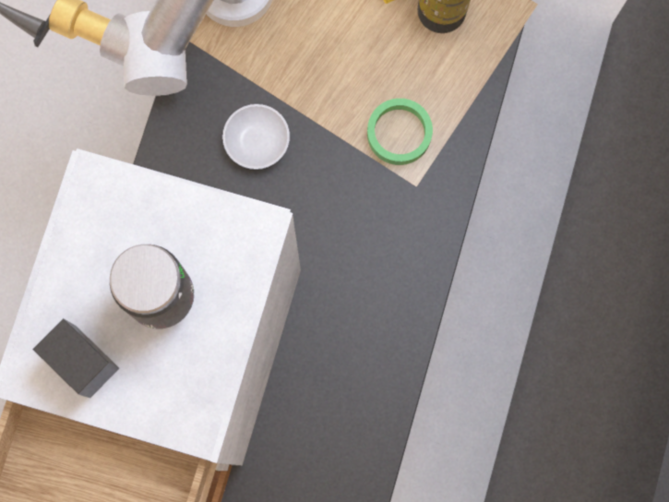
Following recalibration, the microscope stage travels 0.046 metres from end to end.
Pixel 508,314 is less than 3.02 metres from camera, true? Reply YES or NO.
YES.
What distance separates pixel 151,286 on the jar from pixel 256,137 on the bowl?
About 0.62 metres, straight-line.
